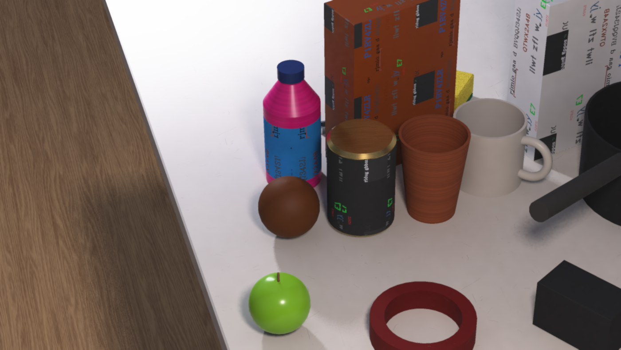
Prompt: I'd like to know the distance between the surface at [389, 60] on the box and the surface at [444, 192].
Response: Approx. 0.5 ft

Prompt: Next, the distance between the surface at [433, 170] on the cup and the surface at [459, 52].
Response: Approx. 1.3 ft

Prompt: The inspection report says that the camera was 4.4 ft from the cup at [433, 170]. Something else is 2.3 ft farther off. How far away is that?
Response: 6.7 ft

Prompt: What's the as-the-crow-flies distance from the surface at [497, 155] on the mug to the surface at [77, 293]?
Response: Approx. 4.1 ft

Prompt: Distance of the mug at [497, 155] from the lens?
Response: Approx. 4.6 ft

